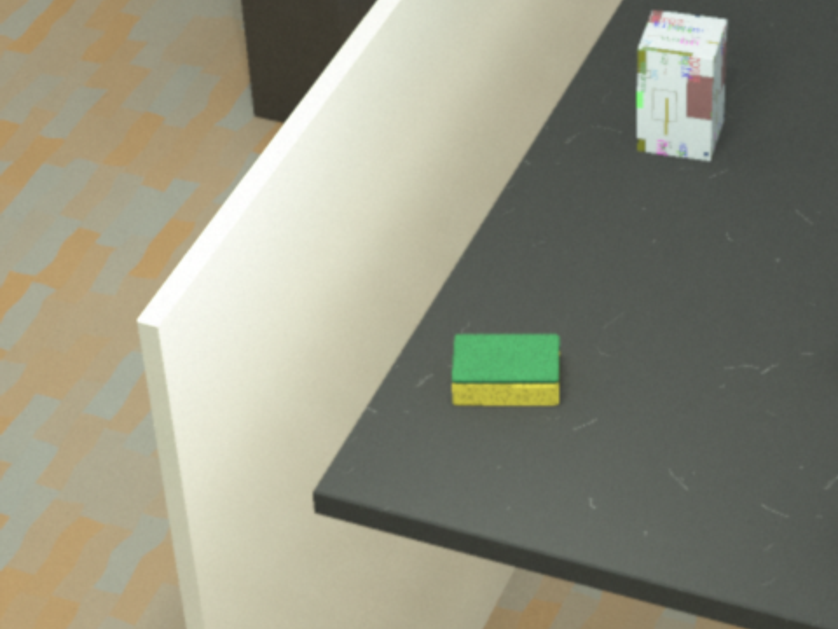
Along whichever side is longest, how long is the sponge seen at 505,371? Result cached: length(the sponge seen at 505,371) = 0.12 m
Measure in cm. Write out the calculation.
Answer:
Physical size = 12.0 cm, as given
So the length is 12.0 cm.
